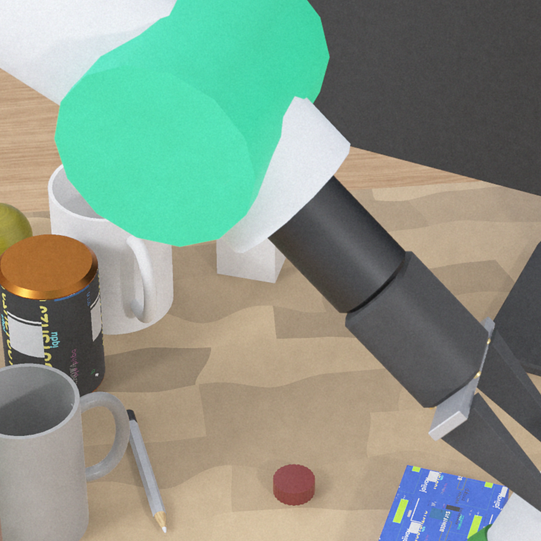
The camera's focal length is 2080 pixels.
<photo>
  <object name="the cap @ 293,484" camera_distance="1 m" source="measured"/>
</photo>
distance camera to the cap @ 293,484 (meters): 1
